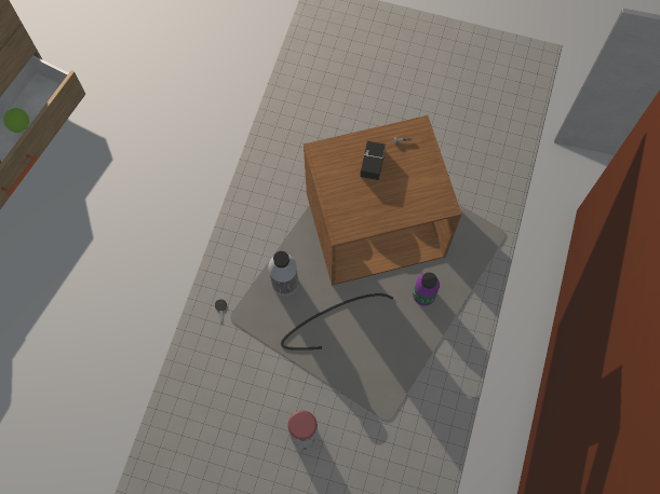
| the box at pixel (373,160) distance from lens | 1.57 m. |
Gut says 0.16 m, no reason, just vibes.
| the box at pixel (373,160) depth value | 1.57 m. |
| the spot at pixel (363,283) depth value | 1.76 m. |
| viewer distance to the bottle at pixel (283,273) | 1.64 m. |
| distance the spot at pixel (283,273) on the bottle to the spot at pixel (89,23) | 1.74 m. |
